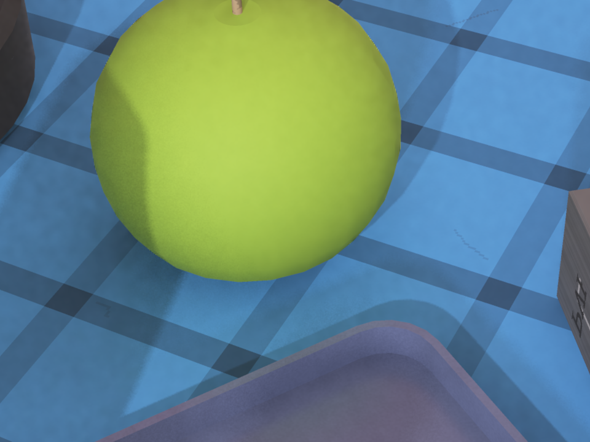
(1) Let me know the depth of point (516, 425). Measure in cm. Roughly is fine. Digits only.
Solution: 37
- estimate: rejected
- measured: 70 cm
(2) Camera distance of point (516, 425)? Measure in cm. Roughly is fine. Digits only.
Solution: 70
